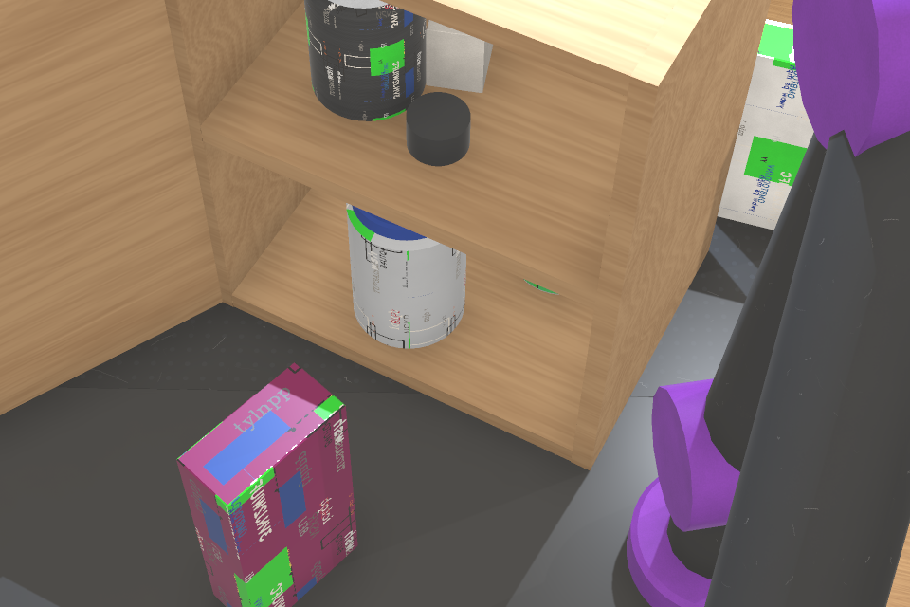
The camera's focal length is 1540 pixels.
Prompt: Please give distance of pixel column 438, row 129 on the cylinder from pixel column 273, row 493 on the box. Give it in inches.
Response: 9.7 inches

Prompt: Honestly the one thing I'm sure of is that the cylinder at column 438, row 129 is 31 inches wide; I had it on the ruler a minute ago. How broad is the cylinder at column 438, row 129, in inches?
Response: That 31 inches doesn't fit this picture. I'd estimate 1.5 inches.

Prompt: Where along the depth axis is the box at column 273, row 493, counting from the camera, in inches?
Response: 34.9 inches

